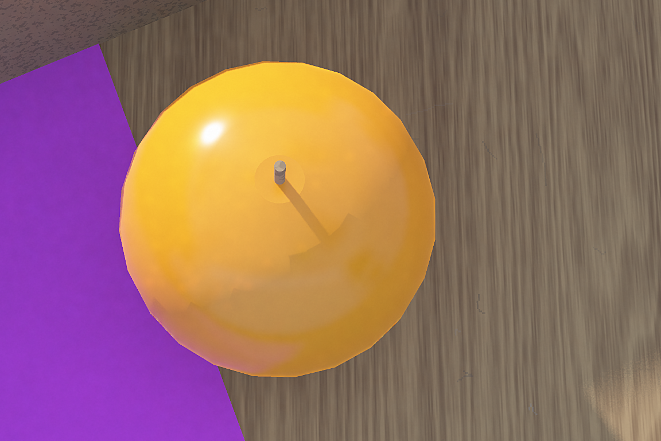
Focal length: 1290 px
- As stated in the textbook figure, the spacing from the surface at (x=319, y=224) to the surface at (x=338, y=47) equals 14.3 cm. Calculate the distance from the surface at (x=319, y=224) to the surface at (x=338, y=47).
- 14.3 cm
